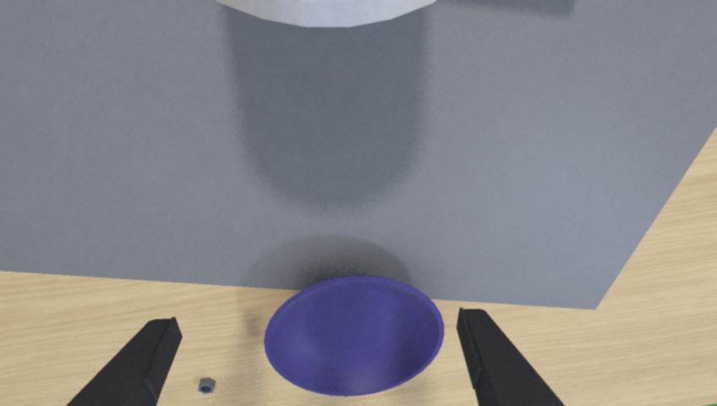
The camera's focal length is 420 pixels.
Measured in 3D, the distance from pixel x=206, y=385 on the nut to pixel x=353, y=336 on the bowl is 10 cm.
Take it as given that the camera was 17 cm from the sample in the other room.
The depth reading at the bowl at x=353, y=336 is 26 cm.
